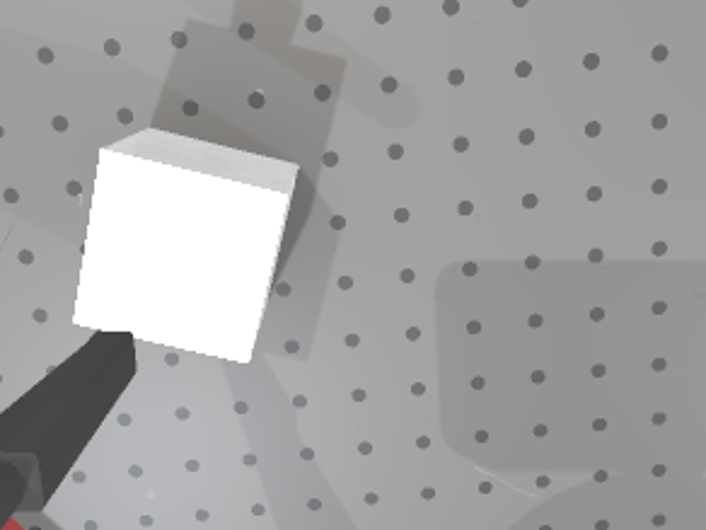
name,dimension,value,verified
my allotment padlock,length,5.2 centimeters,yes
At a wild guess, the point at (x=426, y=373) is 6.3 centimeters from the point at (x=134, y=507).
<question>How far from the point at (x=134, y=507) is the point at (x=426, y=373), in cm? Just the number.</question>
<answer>7.6</answer>
